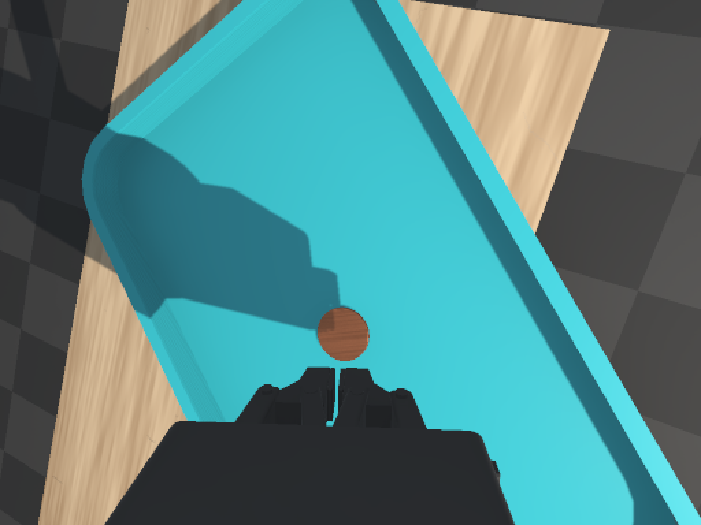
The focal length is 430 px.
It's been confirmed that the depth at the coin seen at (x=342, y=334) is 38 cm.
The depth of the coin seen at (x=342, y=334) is 38 cm.
